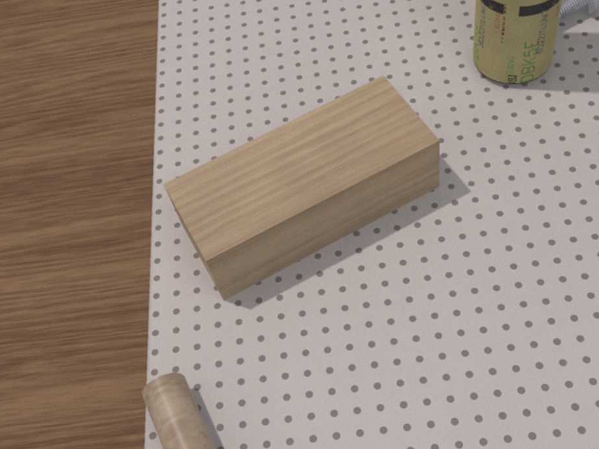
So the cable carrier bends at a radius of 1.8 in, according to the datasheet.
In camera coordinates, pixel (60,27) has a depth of 69.1 in.
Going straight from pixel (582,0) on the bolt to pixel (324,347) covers 12 in.
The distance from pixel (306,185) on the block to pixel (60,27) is 56.6 in.
